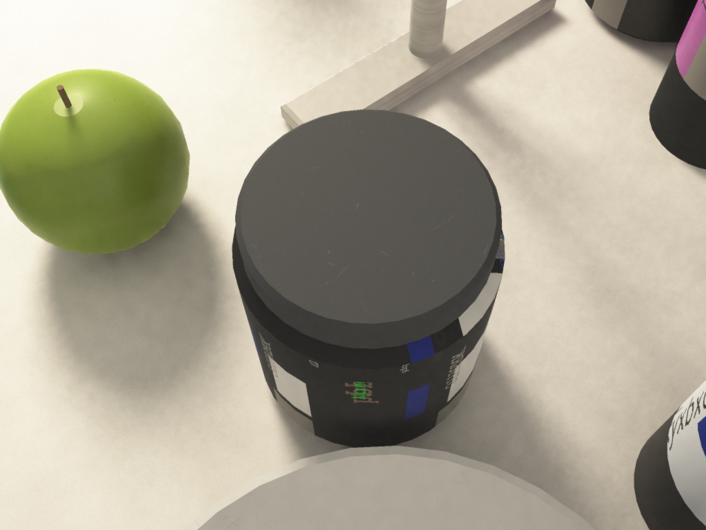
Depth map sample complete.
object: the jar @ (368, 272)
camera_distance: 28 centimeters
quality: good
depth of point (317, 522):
33.8 centimeters
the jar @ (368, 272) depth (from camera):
28 centimeters
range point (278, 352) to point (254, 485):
5.9 centimeters
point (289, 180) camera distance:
30 centimeters
